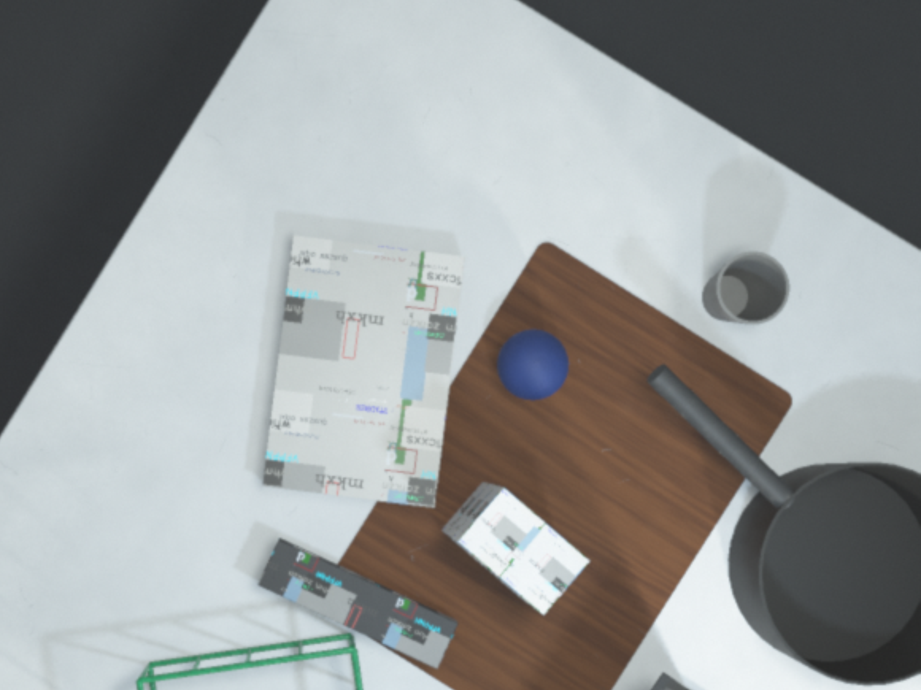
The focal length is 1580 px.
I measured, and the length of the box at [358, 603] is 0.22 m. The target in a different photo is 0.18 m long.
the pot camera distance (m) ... 1.82
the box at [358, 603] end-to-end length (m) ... 0.22
